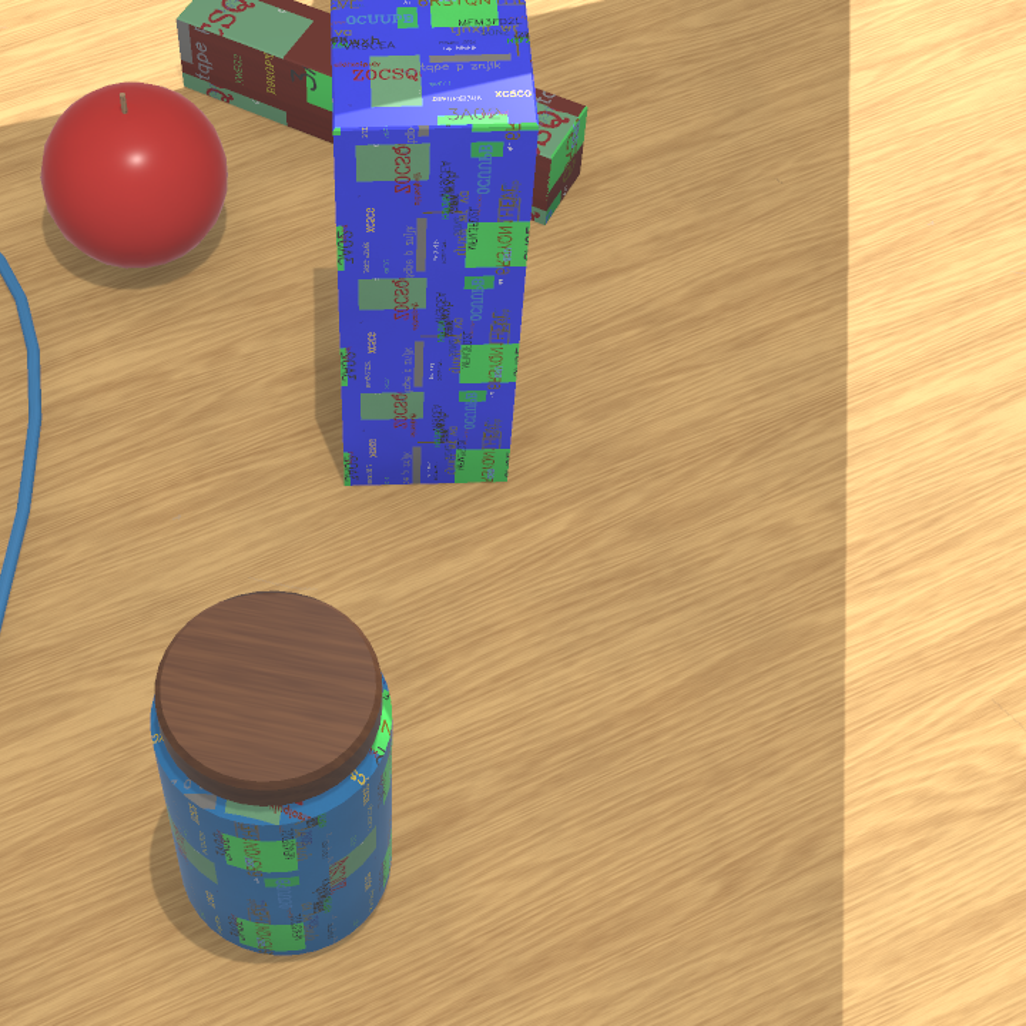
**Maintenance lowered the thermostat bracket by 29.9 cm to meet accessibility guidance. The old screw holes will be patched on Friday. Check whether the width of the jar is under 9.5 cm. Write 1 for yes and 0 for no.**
1

